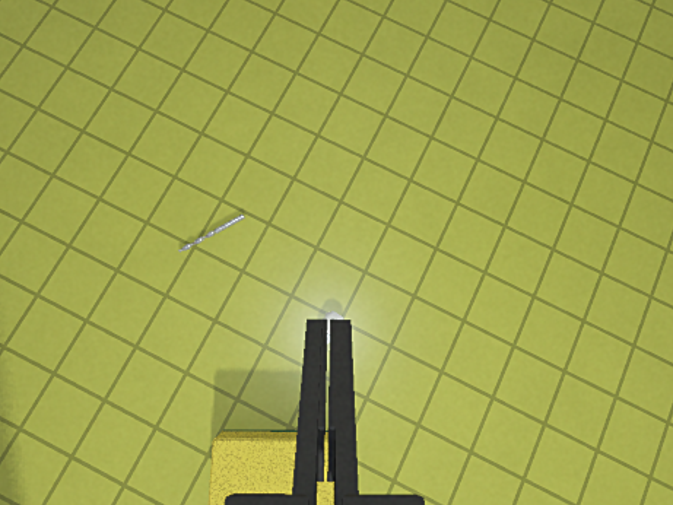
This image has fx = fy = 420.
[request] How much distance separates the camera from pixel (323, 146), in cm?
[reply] about 45.1 cm
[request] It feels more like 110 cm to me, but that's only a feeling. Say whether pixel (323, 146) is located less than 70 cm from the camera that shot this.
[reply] yes
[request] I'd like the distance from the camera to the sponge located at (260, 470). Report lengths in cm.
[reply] about 35.4 cm
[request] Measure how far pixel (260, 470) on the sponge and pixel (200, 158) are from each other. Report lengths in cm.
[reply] about 30.7 cm
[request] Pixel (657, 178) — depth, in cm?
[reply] about 45.5 cm
